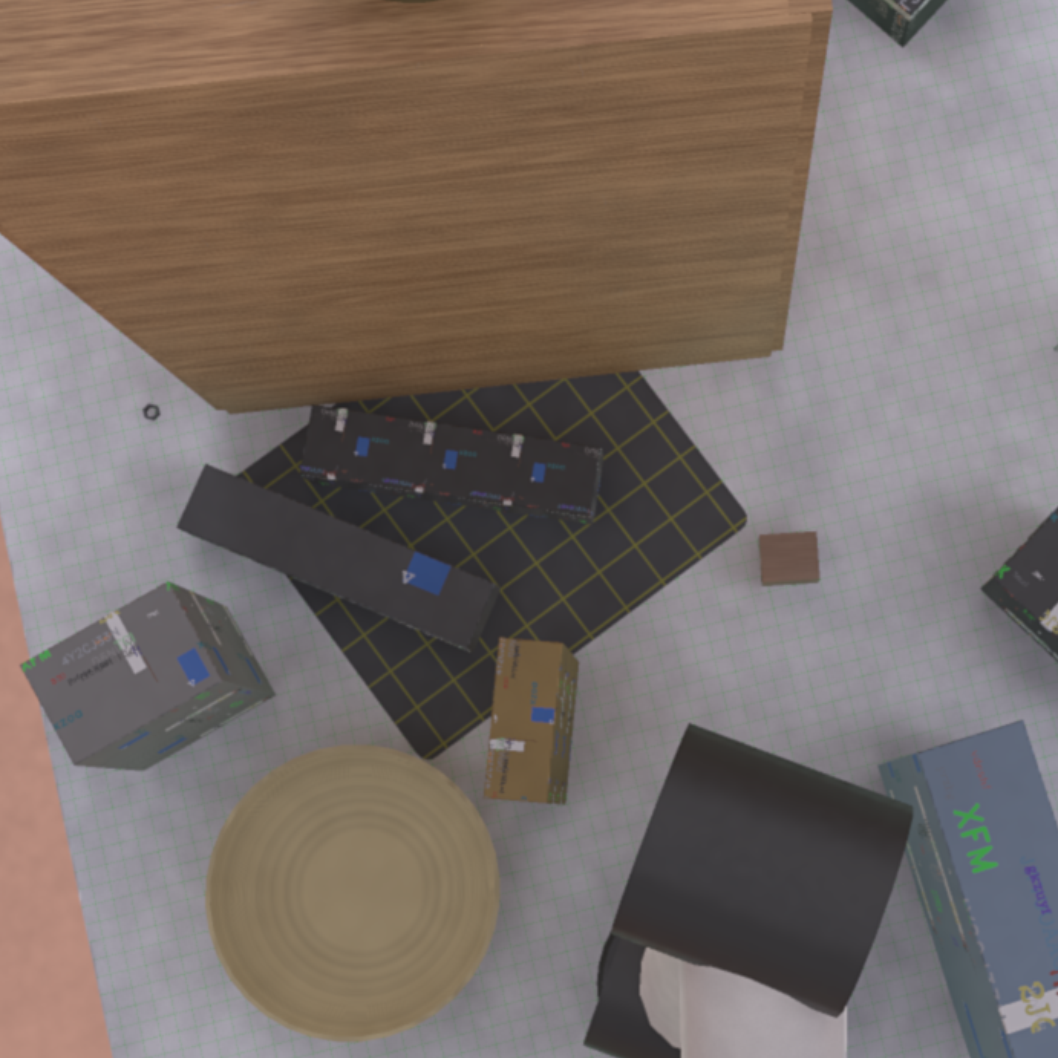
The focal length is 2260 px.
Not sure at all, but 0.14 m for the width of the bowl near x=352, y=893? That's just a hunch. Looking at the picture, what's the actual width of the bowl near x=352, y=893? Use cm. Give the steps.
Depth: about 139.9 cm
Opposite edges: (205, 892), (498, 892)
Span in the image = 498 - 205 = 293 px
Real span = depth * span in the image / focal length = 139.9 * 293 / 2260 = 18.1 cm
